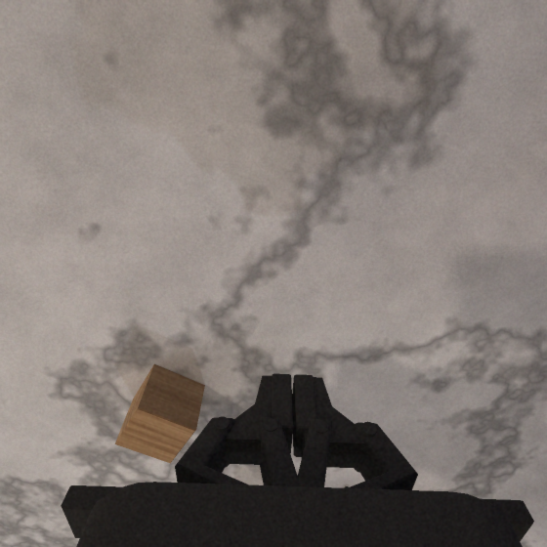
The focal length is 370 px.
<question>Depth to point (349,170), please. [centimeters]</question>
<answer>Approx. 16 centimeters.</answer>
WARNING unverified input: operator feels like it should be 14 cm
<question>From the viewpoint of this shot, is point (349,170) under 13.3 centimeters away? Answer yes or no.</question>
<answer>No.</answer>
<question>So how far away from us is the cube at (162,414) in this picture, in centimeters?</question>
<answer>Approx. 18.7 centimeters.</answer>
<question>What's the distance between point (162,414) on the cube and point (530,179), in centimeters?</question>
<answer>Approx. 20.3 centimeters.</answer>
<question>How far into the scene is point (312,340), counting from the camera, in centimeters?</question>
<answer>Approx. 20.4 centimeters.</answer>
